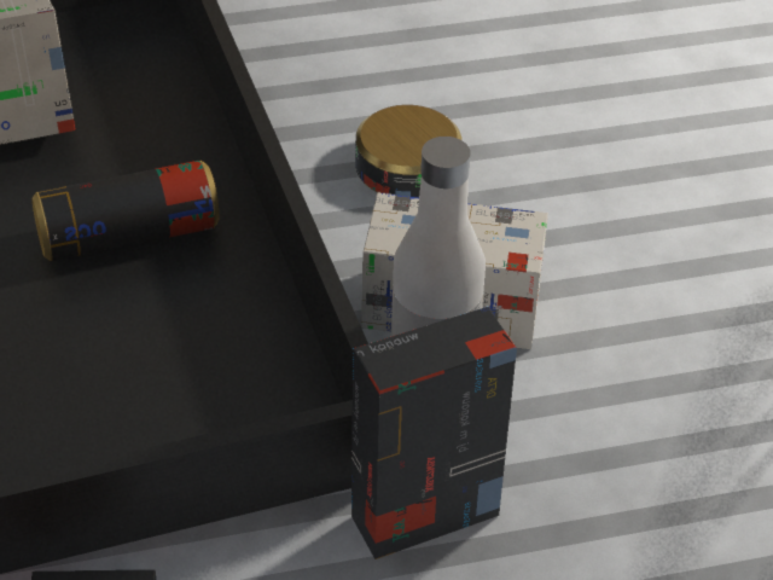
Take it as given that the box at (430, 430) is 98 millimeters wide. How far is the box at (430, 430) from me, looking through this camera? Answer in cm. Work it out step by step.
True size = 9.8 cm (from the question)
Opposite edges: (353, 432), (506, 434)
Size in pixels = sqrt((506 - 353)^2 + (434 - 432)^2) = 153 px
Focal length: about 1750 px
Depth = focal length * true size / size in pixels = 1750 * 9.8 / 153 = 112.1 cm
